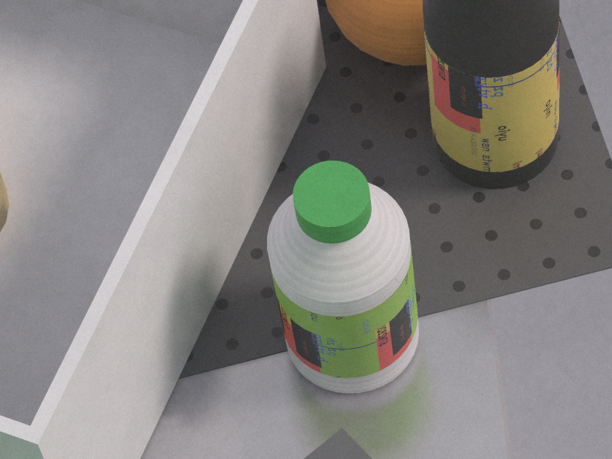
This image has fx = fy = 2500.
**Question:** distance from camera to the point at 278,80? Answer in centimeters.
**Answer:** 107.9 centimeters

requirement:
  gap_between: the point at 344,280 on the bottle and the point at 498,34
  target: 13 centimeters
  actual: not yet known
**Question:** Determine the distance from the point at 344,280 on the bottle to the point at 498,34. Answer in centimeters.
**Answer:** 11.9 centimeters

